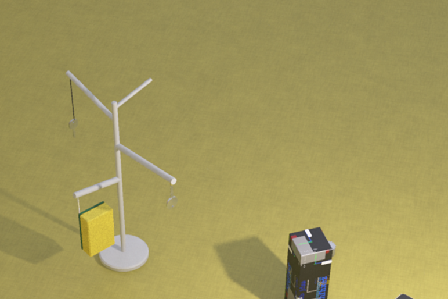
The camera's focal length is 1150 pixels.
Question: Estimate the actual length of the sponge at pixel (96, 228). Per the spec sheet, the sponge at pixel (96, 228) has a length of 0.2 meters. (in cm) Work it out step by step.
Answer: Physical size ≈ 20.0 cm, as given
No estimate is needed, so the answer is 20.0 cm.
